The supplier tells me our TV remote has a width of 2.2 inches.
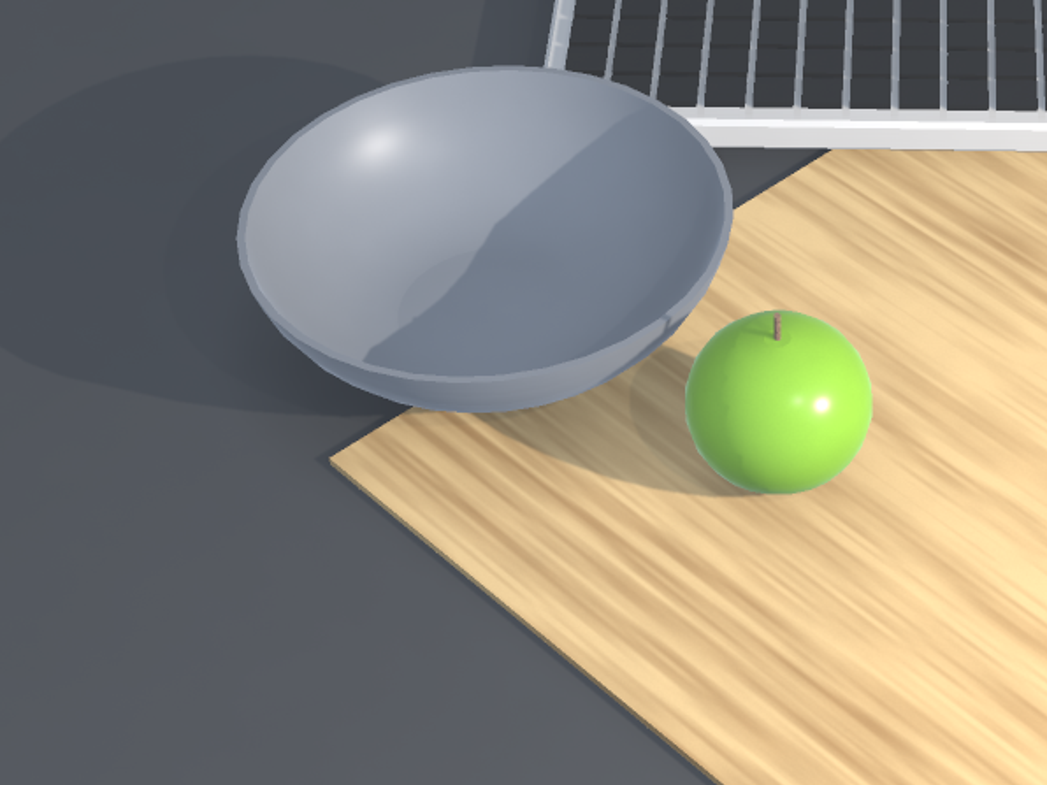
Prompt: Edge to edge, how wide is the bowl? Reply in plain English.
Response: Around 6.9 inches, I'd say.

